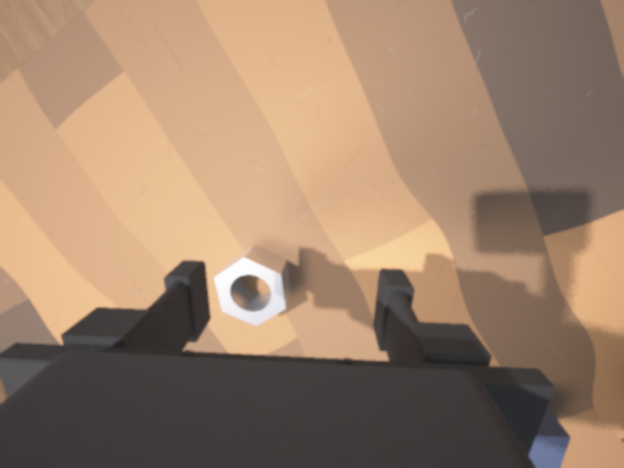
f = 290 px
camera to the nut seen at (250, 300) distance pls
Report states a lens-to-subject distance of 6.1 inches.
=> You said it's 6.1 inches.
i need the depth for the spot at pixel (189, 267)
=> 3.5 inches.
